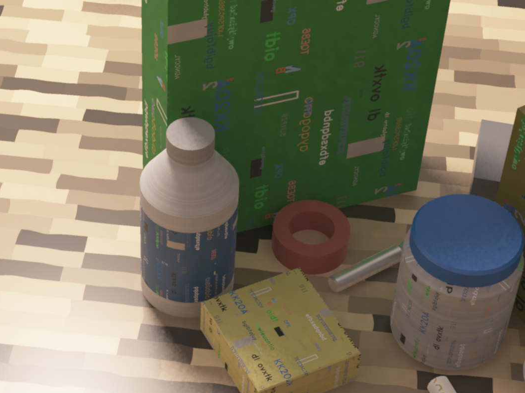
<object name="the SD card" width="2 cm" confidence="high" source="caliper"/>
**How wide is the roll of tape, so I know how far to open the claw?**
5.3 cm, roughly.

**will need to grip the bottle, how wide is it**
6.2 cm

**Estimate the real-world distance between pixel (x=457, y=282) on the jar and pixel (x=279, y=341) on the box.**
Around 12 cm.

